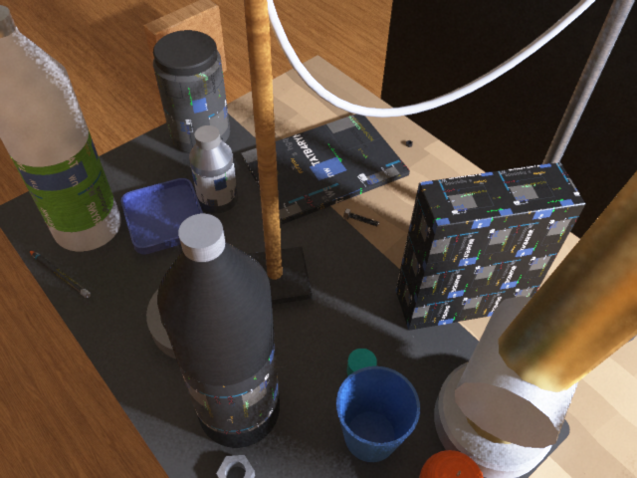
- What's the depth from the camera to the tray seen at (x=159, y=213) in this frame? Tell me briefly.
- Somewhere near 82.8 cm.
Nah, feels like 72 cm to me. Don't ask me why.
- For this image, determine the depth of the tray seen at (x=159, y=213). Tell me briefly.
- 82.8 cm or so.
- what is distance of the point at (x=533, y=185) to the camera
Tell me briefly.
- About 60.5 cm from the camera.
